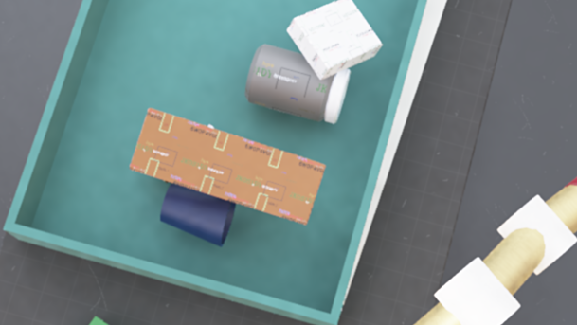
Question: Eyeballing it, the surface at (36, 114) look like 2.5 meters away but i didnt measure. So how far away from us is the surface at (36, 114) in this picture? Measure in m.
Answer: 2.15

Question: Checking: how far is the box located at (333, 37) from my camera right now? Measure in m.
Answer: 1.4

